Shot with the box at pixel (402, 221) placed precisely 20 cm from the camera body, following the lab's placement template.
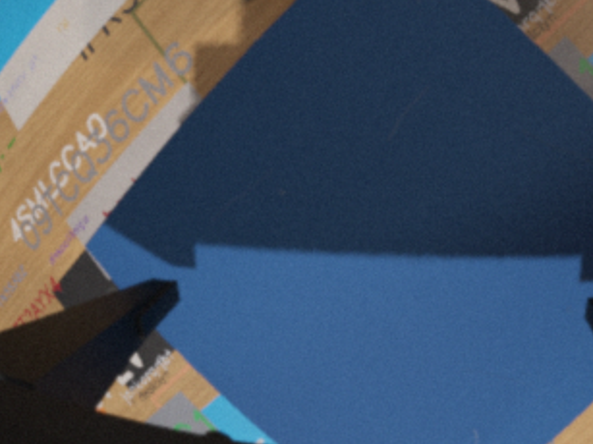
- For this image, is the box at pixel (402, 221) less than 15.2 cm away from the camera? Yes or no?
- No
